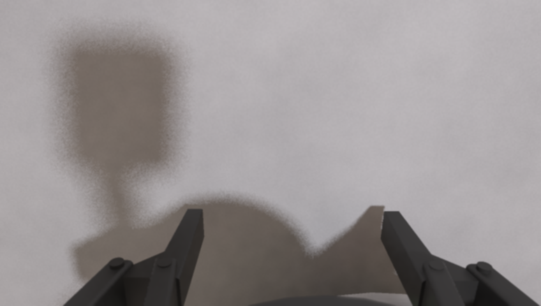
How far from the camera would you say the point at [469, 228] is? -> About 7in.
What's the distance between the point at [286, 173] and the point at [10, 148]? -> About 4.6in.
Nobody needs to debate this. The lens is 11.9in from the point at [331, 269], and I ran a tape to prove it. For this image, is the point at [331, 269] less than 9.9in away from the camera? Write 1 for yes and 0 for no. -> 0
